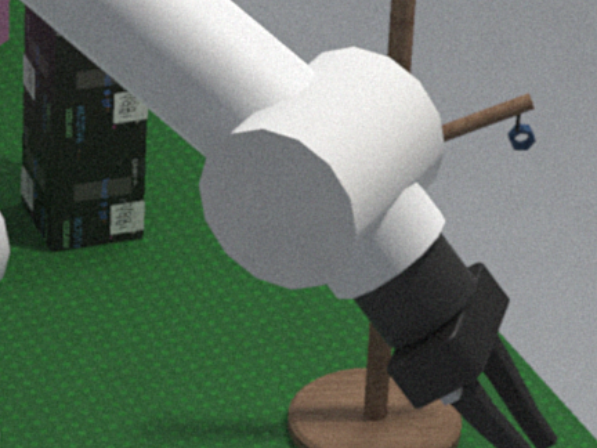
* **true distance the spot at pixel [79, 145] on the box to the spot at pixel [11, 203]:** 0.4 feet.
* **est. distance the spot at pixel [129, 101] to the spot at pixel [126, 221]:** 0.3 feet.
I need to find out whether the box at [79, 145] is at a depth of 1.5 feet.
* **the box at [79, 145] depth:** 10.6 feet.
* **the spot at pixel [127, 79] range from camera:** 8.8 feet.
